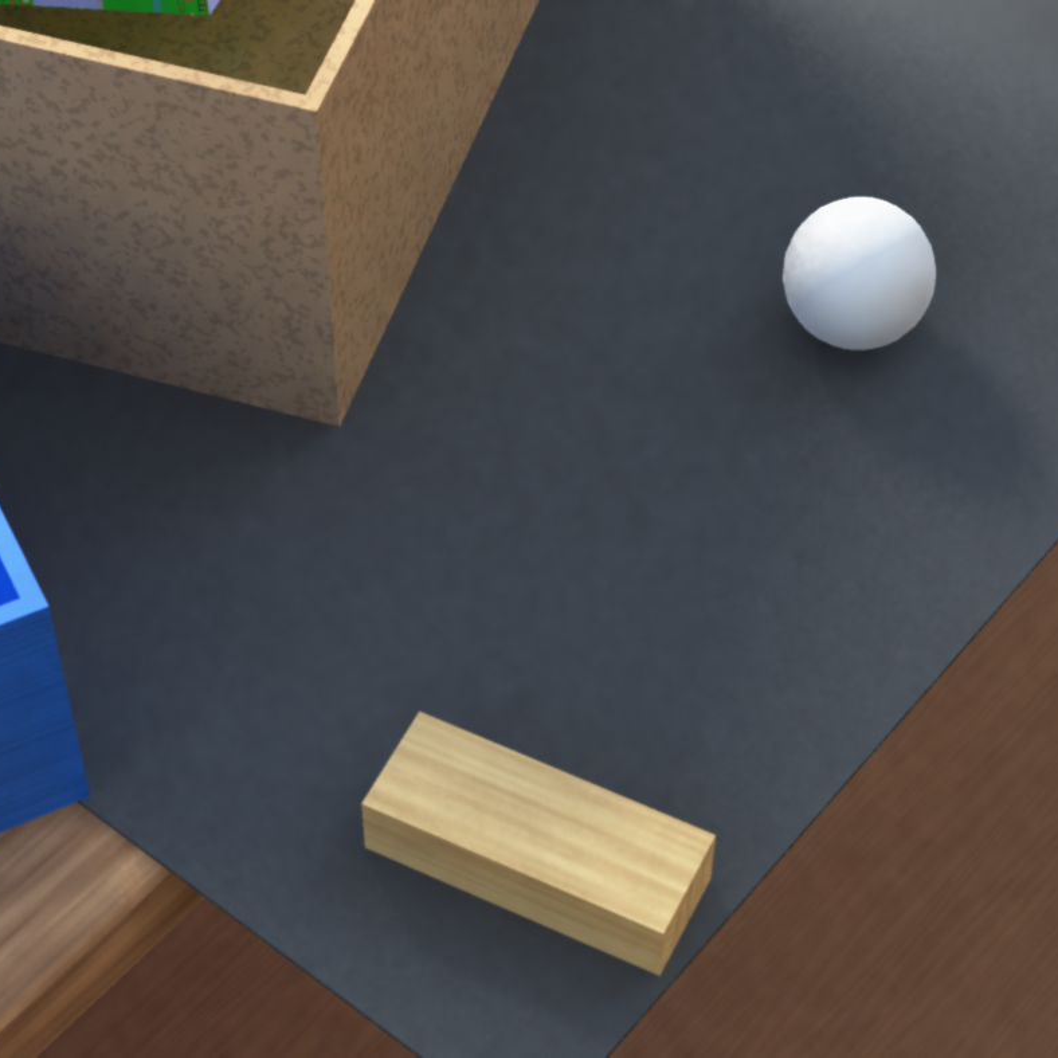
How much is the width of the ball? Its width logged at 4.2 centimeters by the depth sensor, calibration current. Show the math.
Physical span = 4.2 cm (your figure)
There's nothing to calculate: the width is 4.2 cm.
